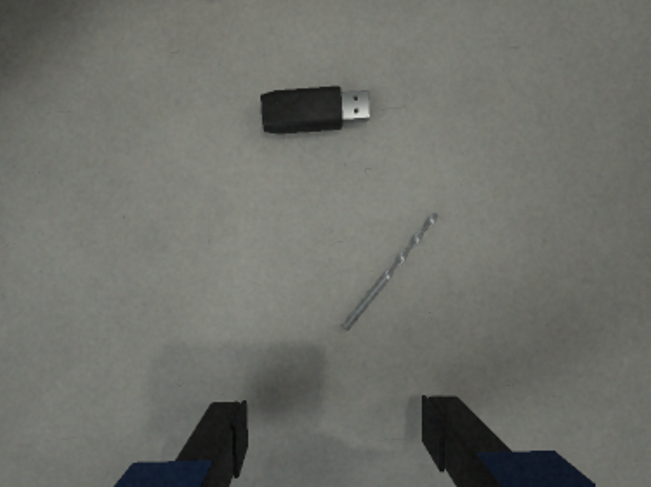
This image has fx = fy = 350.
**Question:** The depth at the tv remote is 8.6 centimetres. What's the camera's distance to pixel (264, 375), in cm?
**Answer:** approx. 15.6 centimetres

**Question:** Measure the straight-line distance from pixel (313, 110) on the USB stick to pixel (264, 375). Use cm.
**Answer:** approx. 12.1 centimetres

